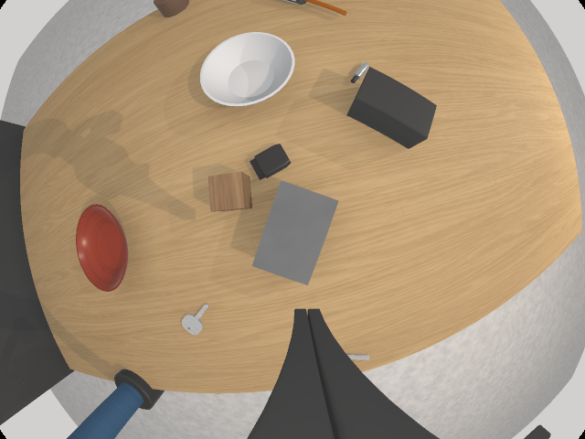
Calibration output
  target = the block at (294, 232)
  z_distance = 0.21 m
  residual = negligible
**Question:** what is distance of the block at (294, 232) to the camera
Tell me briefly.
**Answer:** In camera coordinates, the block at (294, 232) has a depth of 0.21 m.

